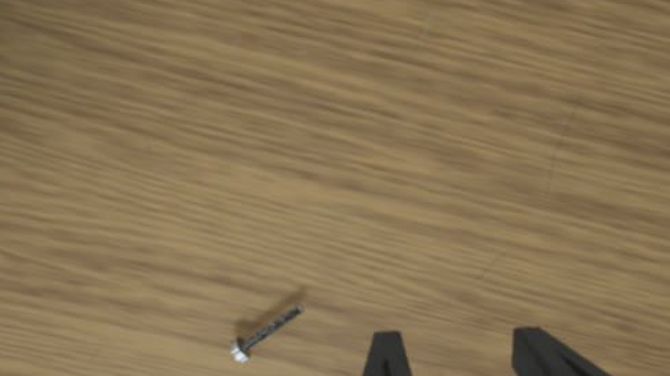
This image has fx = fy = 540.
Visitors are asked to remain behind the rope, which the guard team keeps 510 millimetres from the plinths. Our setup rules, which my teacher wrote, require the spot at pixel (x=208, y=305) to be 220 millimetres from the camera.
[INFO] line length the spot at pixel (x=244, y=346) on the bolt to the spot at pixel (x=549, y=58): 122 millimetres
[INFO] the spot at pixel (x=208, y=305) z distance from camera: 167 millimetres
